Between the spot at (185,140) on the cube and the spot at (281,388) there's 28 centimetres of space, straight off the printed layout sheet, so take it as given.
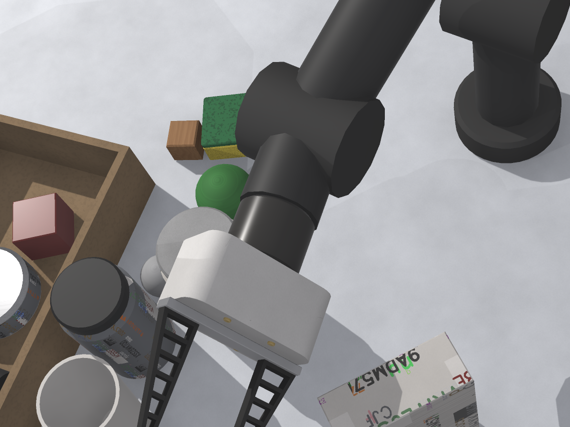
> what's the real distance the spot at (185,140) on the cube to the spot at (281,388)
28 centimetres.
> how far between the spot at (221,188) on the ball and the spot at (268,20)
Approximately 17.8 centimetres.
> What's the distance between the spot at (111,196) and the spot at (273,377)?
Approximately 16.8 centimetres.
